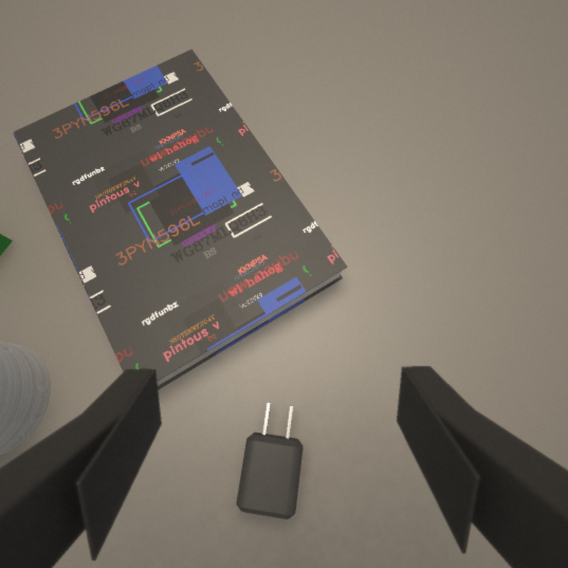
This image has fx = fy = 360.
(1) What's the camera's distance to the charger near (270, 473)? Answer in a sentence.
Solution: It's roughly 0.182 meters from the lens.
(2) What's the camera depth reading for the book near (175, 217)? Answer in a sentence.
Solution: It's roughly 0.227 meters from the lens.
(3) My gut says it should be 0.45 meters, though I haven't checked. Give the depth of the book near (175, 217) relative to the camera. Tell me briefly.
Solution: Approximately 0.227 meters.
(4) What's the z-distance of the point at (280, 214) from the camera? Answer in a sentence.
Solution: I'd say 0.226 meters.
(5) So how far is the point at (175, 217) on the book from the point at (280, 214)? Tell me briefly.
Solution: 0.066 meters
